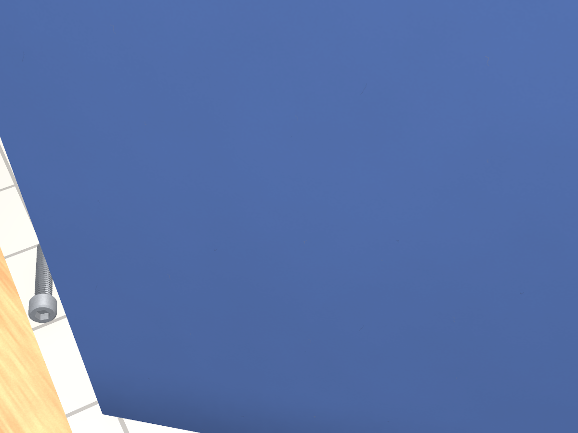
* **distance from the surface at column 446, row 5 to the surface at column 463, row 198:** 5.6cm
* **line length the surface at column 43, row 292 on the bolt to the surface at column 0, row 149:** 13.2cm
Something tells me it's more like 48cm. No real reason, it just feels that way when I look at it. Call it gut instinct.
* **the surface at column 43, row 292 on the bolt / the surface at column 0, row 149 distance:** 13.2cm
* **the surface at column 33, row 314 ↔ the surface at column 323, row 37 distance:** 23.5cm
